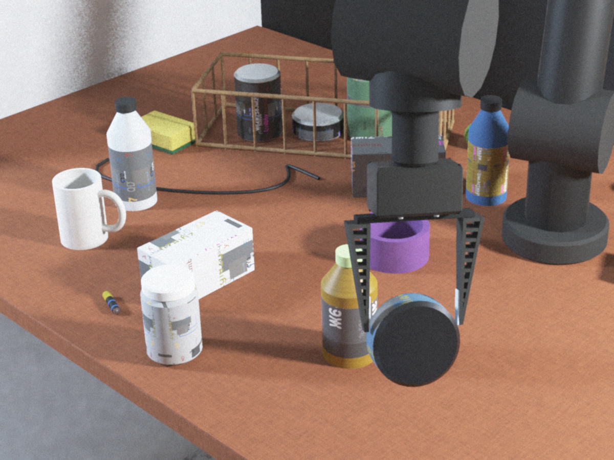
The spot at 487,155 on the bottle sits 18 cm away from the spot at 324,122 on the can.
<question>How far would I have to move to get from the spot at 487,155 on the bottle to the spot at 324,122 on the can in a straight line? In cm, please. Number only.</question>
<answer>18</answer>
